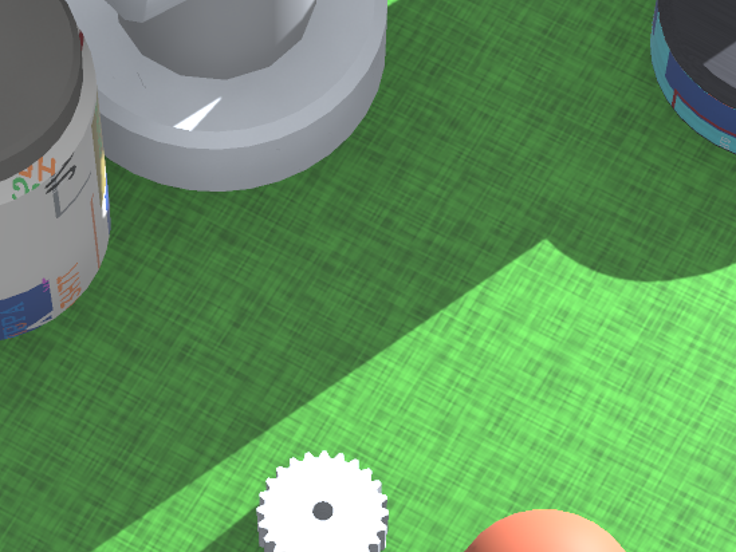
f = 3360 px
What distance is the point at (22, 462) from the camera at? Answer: 102.3 centimeters
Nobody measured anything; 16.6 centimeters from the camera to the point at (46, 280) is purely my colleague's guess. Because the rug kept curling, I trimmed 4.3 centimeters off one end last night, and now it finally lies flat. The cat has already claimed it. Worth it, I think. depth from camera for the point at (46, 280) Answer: 101.6 centimeters
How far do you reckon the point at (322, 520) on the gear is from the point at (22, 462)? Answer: 9.3 centimeters
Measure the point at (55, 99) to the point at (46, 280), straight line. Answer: 7.9 centimeters
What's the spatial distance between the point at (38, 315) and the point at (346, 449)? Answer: 10.3 centimeters
